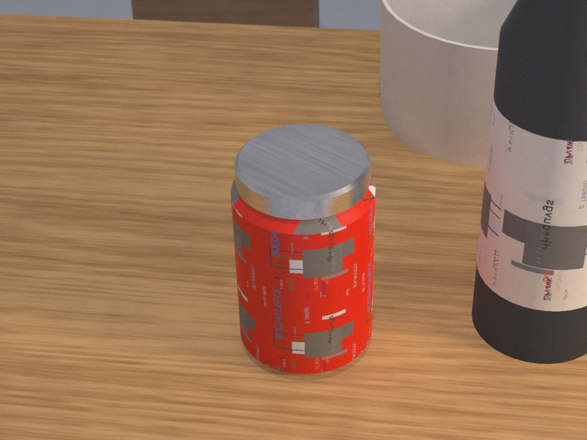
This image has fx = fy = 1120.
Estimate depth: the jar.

About 56.4 cm.

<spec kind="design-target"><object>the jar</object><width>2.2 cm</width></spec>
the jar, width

Maybe 7.4 cm.

